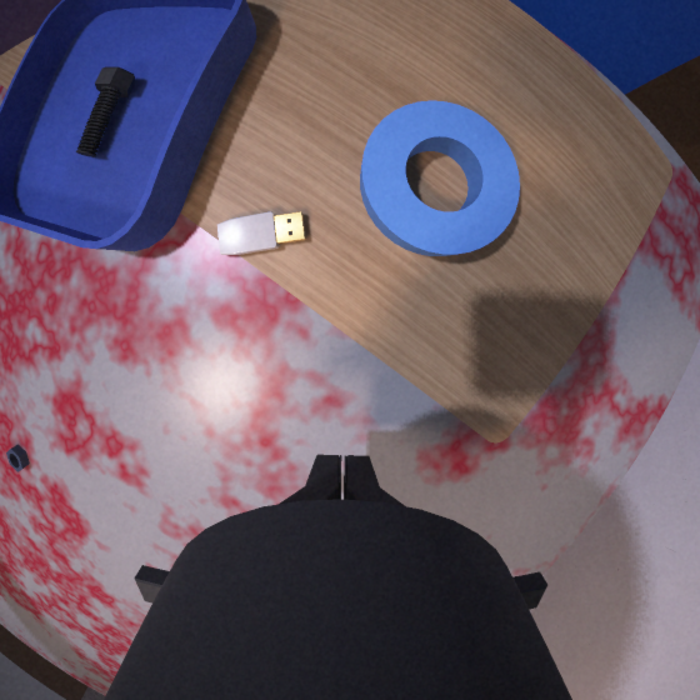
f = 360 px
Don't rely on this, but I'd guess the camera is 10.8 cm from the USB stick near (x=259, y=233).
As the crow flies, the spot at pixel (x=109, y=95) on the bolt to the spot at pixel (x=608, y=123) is 25.9 cm.
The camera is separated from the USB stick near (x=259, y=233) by 14.3 cm.
